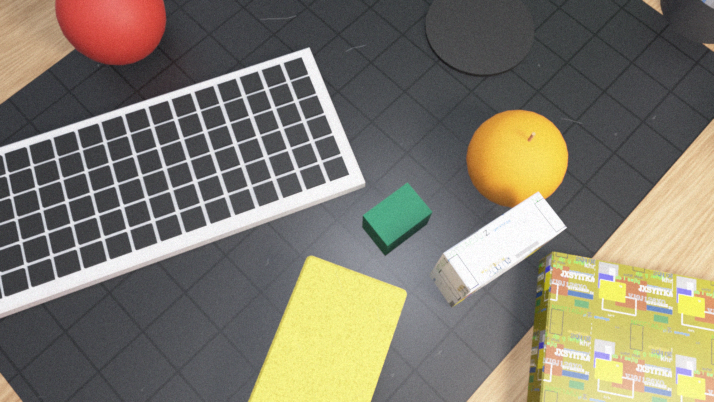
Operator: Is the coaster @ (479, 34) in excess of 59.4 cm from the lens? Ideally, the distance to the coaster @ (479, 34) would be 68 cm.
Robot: No.
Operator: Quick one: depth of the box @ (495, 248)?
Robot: 35.8 cm.
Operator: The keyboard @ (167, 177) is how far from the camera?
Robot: 43.4 cm.
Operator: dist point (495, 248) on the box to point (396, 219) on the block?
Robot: 7.9 cm.
